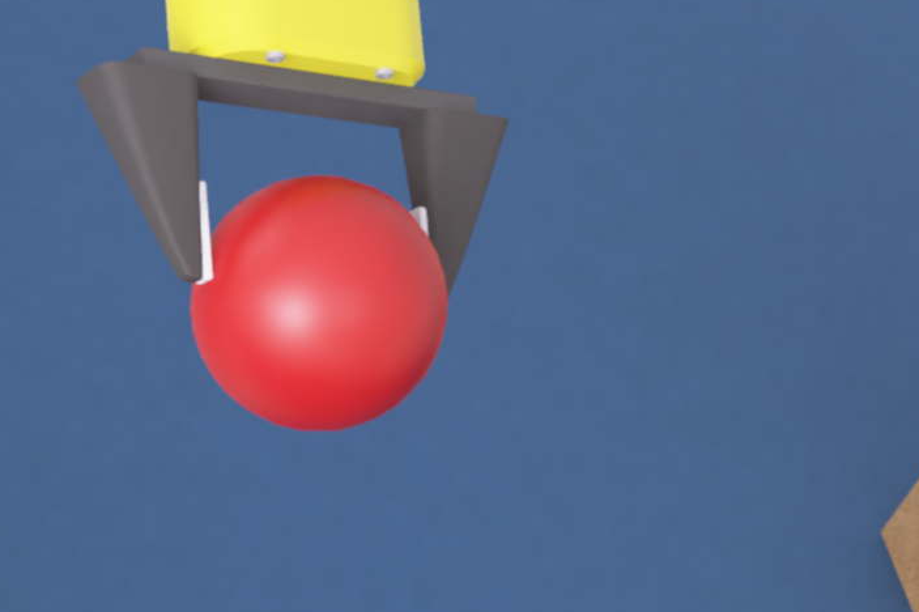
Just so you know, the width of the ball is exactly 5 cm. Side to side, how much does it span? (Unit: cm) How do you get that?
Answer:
Physical span = 5.0 cm (your figure)
No estimate is needed, so the answer is 5.0 cm.
